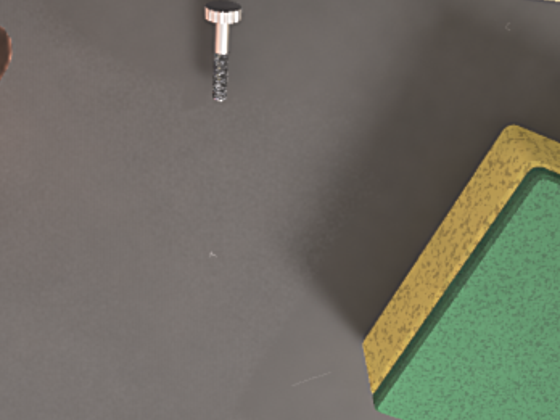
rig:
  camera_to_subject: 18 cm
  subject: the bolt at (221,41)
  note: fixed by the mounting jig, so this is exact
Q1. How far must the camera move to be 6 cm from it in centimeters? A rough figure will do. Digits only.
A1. 12

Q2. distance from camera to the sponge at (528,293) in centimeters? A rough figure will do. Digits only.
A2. 19

